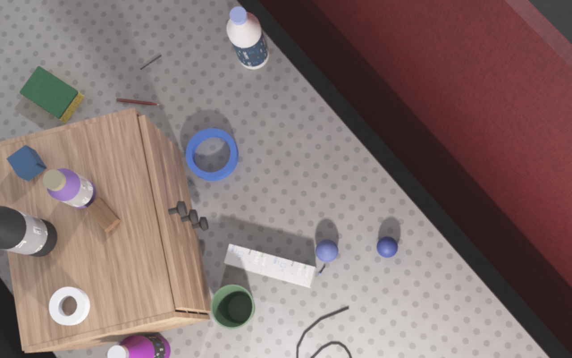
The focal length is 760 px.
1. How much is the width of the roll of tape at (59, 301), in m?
0.063
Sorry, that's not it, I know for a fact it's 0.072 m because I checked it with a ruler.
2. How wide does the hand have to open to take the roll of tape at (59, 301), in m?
0.072
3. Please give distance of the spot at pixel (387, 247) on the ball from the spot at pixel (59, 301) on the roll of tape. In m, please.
0.669
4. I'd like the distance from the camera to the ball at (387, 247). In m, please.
1.602
